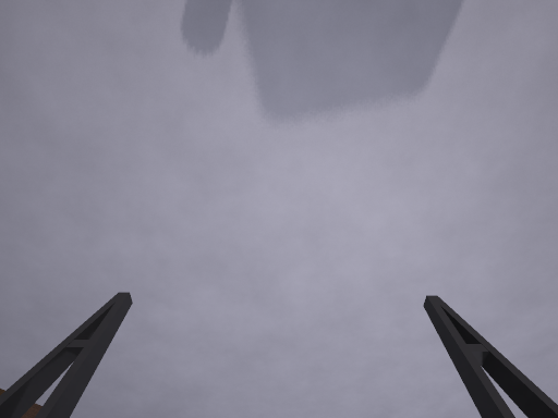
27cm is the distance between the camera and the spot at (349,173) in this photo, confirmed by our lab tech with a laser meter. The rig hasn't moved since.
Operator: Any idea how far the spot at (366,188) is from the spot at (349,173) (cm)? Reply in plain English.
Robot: It comes to 2cm.
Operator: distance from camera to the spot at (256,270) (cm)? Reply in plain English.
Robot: It's 32cm away.
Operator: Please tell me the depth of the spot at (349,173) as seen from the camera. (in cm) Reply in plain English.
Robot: It's 27cm.
